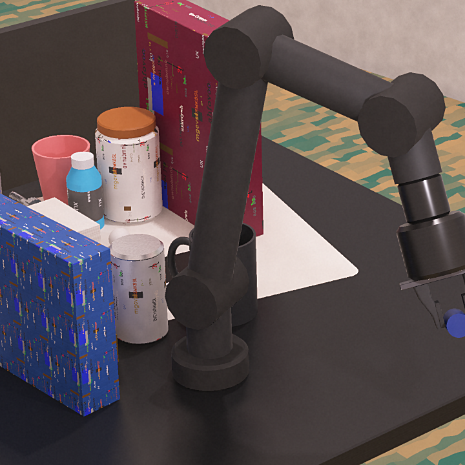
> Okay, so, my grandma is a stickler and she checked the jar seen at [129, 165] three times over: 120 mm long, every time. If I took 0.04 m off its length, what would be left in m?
That would be 0.08 m.
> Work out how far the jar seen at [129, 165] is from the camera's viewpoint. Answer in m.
Along the camera's viewing axis, the jar seen at [129, 165] is 1.88 m out.
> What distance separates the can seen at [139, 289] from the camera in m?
Measured from the camera, the can seen at [139, 289] is 1.66 m away.
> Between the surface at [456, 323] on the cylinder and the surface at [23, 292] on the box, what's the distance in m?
As the crow flies, the surface at [456, 323] on the cylinder to the surface at [23, 292] on the box is 0.38 m.
